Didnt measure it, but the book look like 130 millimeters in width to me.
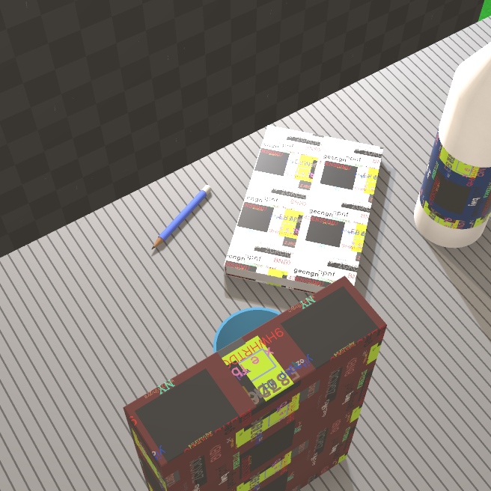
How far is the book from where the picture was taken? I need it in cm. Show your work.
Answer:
Actual span: about 15.1 cm
Opposite edges: (245, 198), (366, 224)
Apparent span = sqrt((366 - 245)^2 + (224 - 198)^2) = 124 px
Focal length: about 840 px
Distance = focal length * actual span / apparent span = 840 * 15.1 / 124 = 102.3 cm
